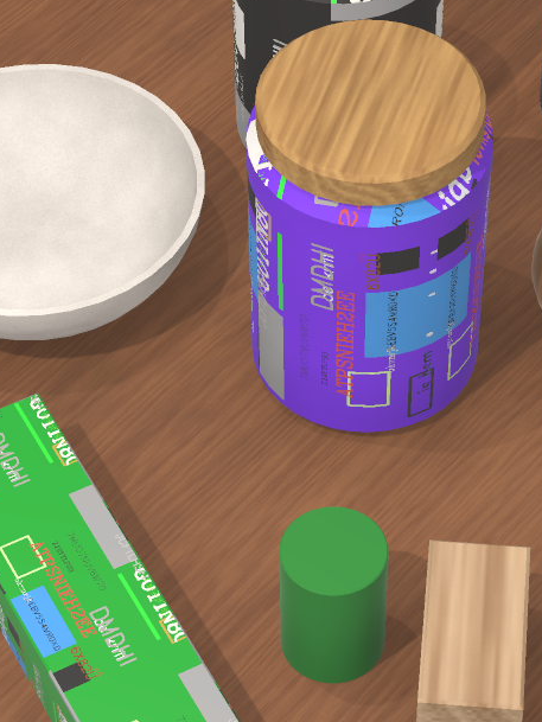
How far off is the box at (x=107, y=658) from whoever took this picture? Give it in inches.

Measured from the camera, the box at (x=107, y=658) is 34.6 in away.

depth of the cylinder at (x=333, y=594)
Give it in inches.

Measured from the camera, the cylinder at (x=333, y=594) is 34.4 in away.

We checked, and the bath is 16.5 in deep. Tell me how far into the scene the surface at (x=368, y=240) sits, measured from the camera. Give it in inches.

The scene depth at the surface at (x=368, y=240) is 35.3 in.

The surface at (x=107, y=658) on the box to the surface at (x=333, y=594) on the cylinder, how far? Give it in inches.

A straight line from the surface at (x=107, y=658) on the box to the surface at (x=333, y=594) on the cylinder would be 3.1 in long.

